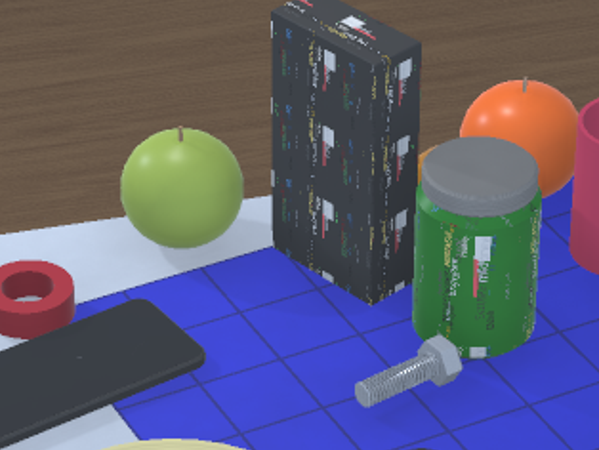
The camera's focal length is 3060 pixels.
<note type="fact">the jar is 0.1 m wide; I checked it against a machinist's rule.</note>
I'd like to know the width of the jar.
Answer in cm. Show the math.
Actual span ≈ 10.0 cm (from the question)
No estimate is needed, so the answer is 10.0 cm.
